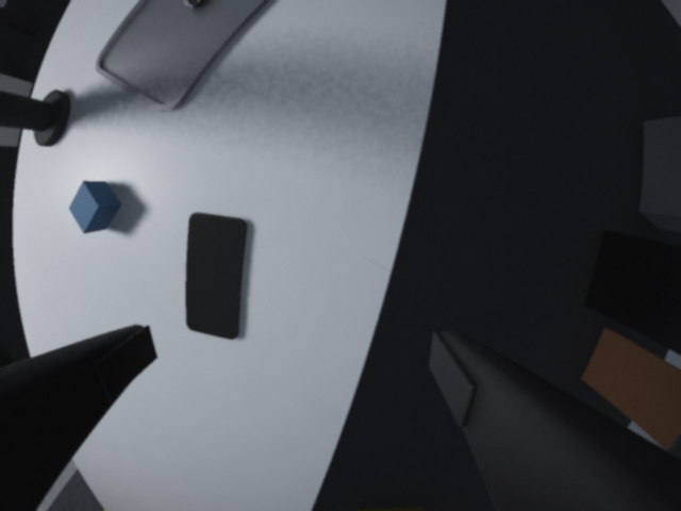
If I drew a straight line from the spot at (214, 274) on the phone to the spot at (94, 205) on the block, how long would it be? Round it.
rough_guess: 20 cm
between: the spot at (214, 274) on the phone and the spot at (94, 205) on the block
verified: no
approx. 17 cm
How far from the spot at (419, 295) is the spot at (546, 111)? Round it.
approx. 124 cm
